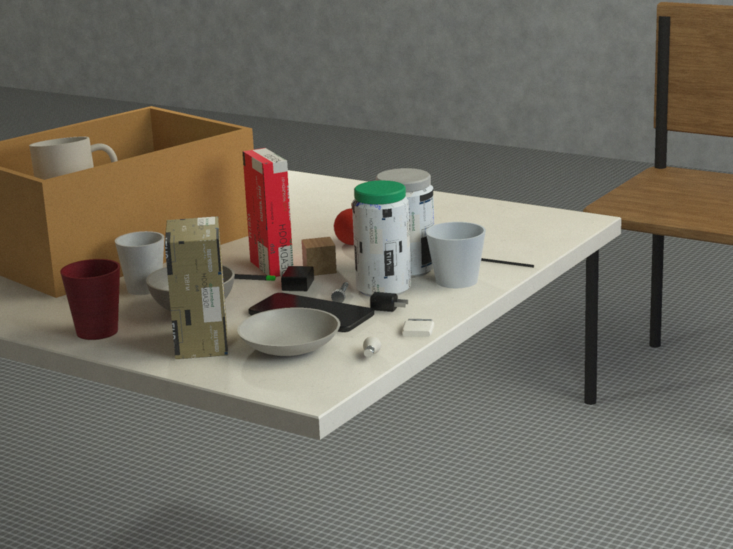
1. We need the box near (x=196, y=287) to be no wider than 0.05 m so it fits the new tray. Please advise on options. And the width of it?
About 0.07 m.
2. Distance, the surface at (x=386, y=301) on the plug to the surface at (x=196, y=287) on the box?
~0.28 m
